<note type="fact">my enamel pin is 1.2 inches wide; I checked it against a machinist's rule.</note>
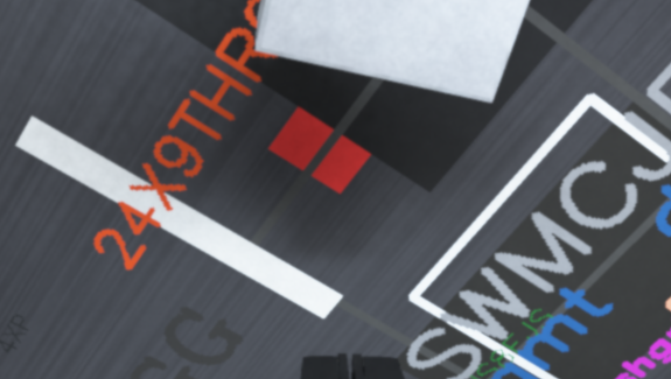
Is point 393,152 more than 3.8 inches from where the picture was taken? yes
